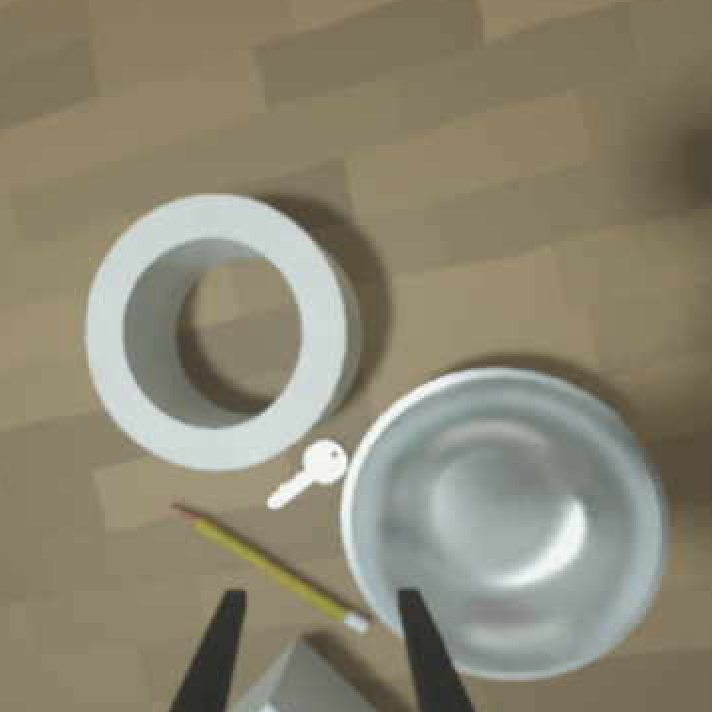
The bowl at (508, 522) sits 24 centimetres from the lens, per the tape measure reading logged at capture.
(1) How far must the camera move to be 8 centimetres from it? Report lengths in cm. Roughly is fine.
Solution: 16
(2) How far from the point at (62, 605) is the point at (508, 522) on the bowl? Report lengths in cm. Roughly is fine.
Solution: 22
